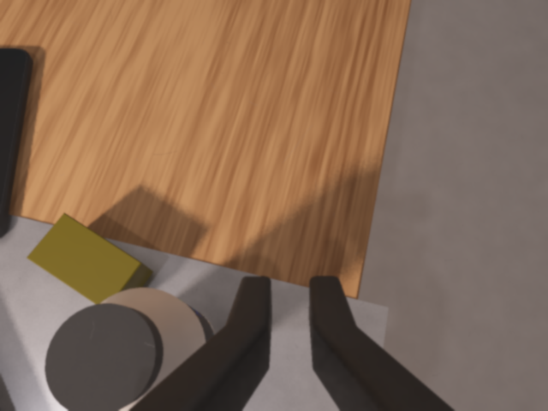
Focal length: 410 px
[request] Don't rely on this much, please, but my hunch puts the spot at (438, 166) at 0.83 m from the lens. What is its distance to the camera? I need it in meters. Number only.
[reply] 1.32
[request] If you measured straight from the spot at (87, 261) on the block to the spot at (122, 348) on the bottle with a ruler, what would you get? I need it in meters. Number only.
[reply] 0.13
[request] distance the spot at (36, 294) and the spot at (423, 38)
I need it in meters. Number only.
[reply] 1.56
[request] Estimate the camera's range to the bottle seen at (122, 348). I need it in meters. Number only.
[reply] 0.12
